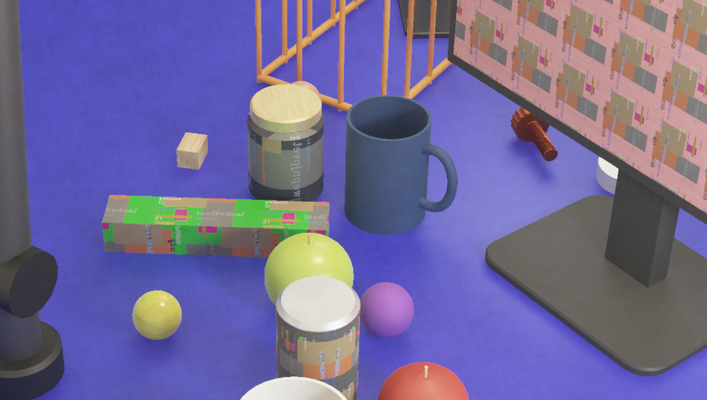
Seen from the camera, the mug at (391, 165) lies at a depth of 53.8 inches.
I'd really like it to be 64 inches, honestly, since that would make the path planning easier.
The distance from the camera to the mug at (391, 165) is 53.8 inches.
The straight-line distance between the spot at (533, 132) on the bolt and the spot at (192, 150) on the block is 13.9 inches.
